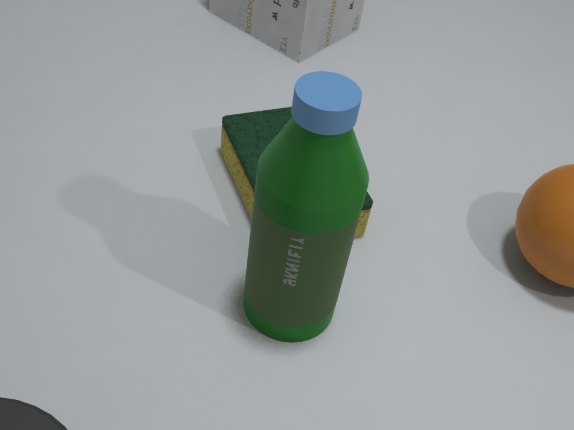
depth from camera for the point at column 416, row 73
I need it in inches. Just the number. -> 23.6
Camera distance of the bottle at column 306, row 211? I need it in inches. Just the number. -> 12.1
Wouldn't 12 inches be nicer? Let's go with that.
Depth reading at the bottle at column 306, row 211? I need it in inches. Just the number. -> 12.1
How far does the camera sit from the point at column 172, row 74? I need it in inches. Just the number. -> 21.9
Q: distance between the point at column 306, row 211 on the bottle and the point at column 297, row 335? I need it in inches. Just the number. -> 3.9
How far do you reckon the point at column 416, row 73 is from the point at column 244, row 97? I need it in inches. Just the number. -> 6.4
